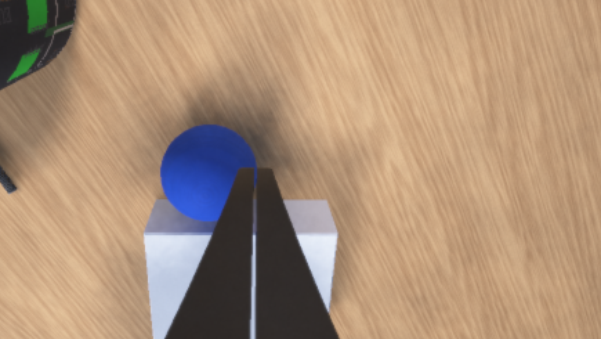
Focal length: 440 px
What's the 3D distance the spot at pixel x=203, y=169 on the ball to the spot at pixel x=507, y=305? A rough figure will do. Measured in 3D, the distance from the spot at pixel x=203, y=169 on the ball to the spot at pixel x=507, y=305 is 8 inches.
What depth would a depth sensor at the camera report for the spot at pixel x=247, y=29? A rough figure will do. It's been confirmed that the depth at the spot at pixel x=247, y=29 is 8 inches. Seen from the camera, the spot at pixel x=247, y=29 lies at a depth of 8 inches.
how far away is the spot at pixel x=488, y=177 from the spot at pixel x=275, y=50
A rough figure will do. Straight-line distance, the spot at pixel x=275, y=50 to the spot at pixel x=488, y=177: 5 inches.
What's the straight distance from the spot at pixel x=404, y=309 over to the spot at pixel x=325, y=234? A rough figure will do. The segment joining the spot at pixel x=404, y=309 and the spot at pixel x=325, y=234 has a length of 4 inches.
